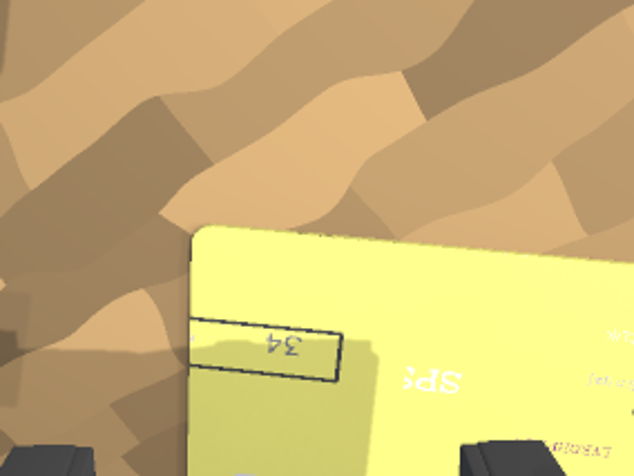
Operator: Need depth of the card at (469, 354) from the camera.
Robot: 13.2 centimeters.
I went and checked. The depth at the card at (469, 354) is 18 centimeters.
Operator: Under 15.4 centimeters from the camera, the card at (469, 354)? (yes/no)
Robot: No.
